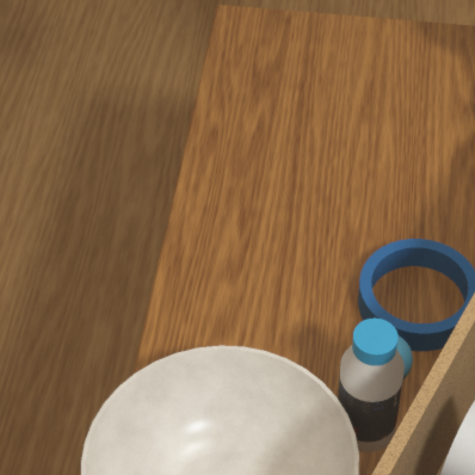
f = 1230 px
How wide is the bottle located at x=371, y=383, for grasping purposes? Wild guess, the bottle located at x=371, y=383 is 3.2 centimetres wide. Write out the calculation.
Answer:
Distance from the camera ≈ 84.2 cm
Edges: (338, 382), (401, 388)
Apparent size = √((401 − 338)² + (388 − 382)²) = 63 px
Real size = distance from the camera × apparent size ÷ focal length = 84.2 × 63 ÷ 1230 = 4.3 cm
